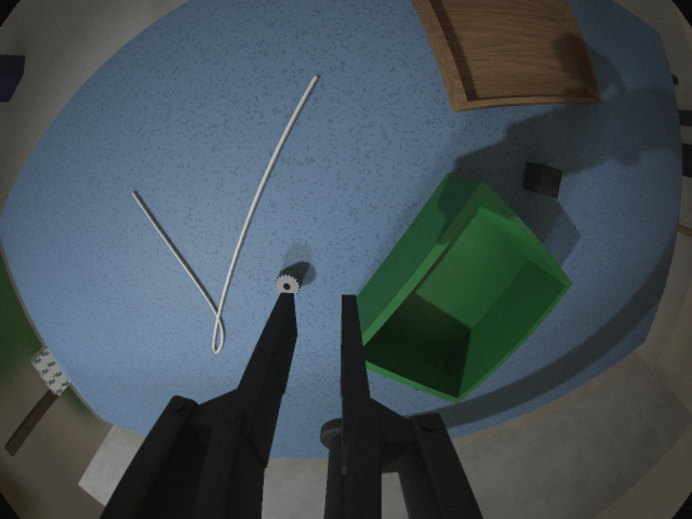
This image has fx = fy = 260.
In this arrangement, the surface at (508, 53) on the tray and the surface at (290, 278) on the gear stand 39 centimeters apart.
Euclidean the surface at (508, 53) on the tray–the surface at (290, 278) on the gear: 39 centimeters
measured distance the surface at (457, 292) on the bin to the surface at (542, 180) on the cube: 18 centimeters
